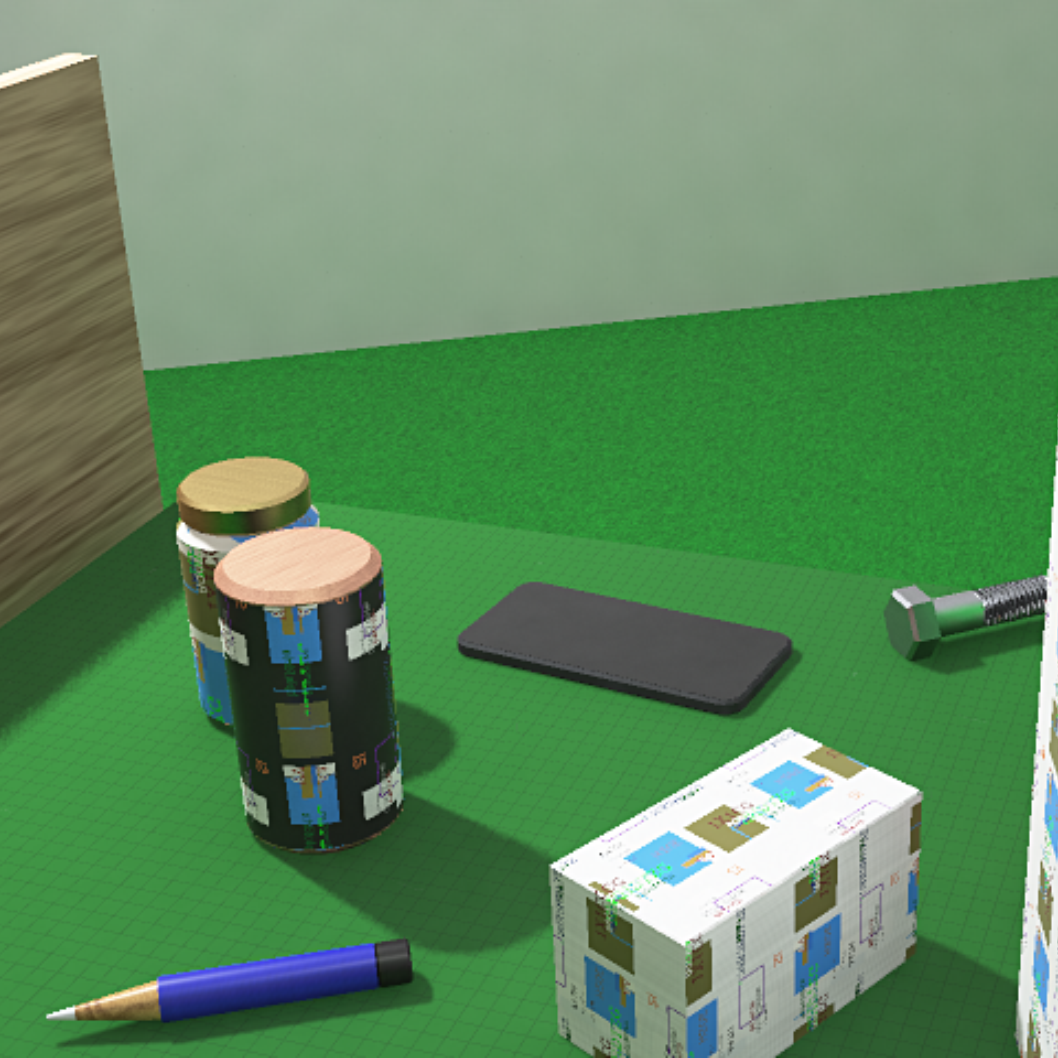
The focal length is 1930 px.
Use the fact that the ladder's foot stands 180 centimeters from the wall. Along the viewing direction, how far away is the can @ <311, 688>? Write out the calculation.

Actual size ≈ 13.3 cm
Endpoints: (293, 530), (333, 852)
Size in pixels = √((333 − 293)² + (852 − 530)²) = 324 px
Distance = focal length × actual size / size in pixels = 1930 × 13.3 / 324 = 79.2 cm
